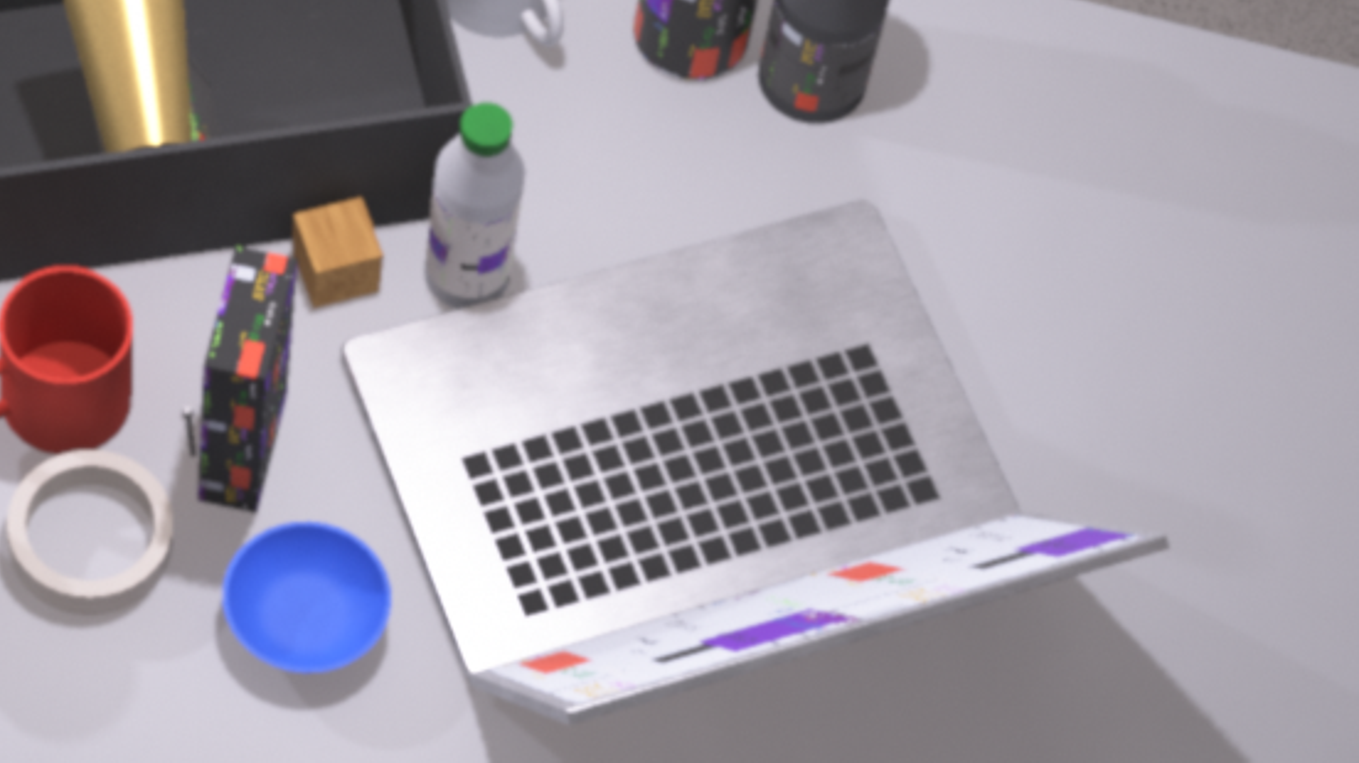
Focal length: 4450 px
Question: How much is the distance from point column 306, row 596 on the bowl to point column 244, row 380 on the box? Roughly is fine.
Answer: around 17 cm

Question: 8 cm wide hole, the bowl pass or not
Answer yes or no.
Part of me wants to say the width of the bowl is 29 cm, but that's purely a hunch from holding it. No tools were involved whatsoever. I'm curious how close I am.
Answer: no

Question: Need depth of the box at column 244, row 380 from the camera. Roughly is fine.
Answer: around 250 cm

